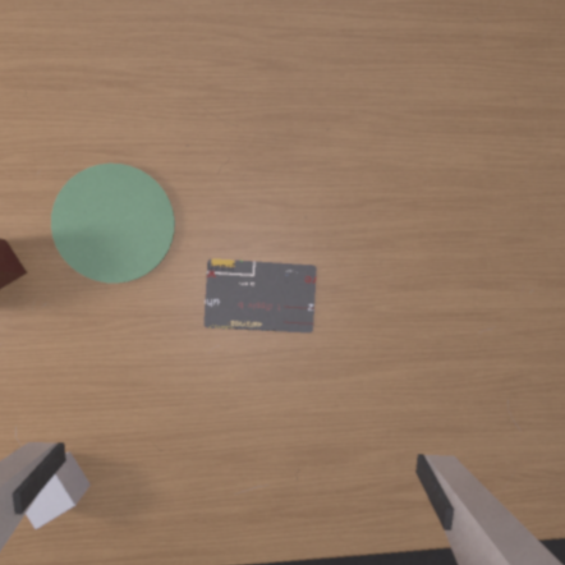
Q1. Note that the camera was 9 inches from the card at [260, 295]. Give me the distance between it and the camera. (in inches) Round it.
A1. 9 inches

